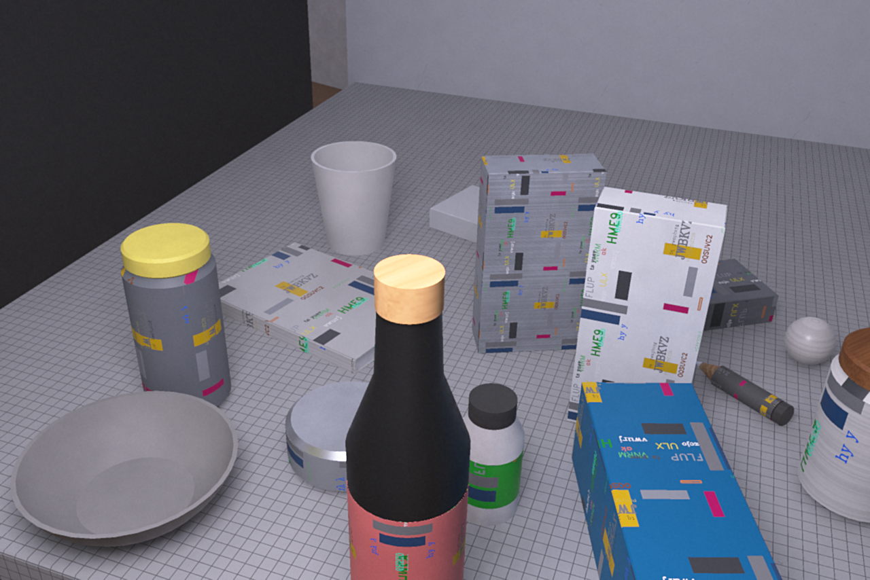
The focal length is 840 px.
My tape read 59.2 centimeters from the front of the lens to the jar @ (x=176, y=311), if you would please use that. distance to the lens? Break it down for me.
Distance from the camera = 59.2 cm (given)
Answer: 59.2 cm
